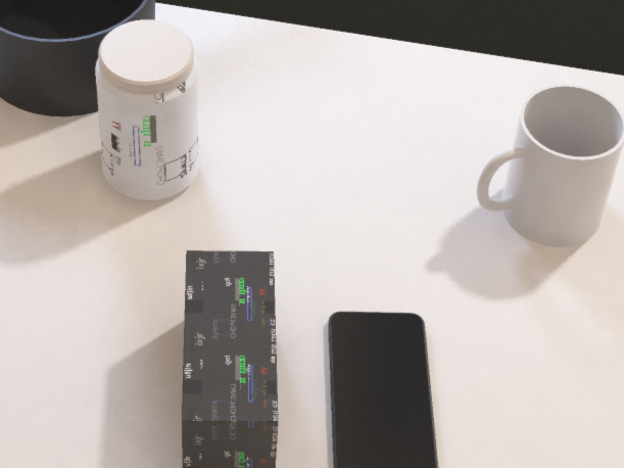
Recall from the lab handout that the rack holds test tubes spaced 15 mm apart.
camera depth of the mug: 1189 mm.
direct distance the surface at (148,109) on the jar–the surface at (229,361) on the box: 233 mm.
